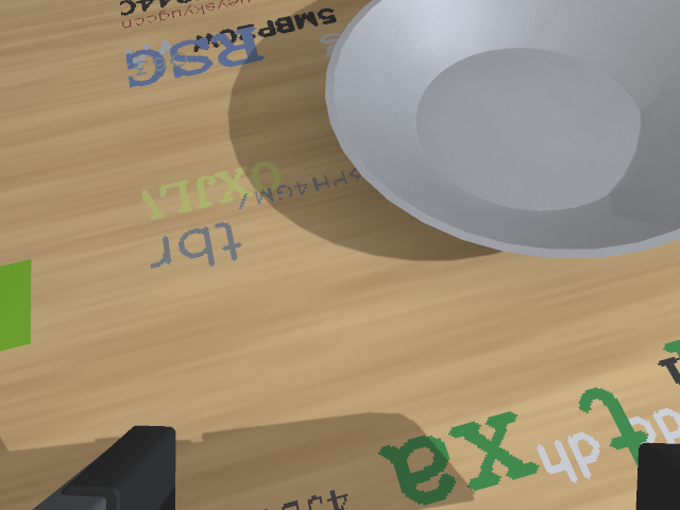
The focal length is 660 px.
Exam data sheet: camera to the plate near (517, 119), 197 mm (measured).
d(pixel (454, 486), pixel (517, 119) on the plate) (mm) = 109
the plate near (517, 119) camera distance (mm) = 197
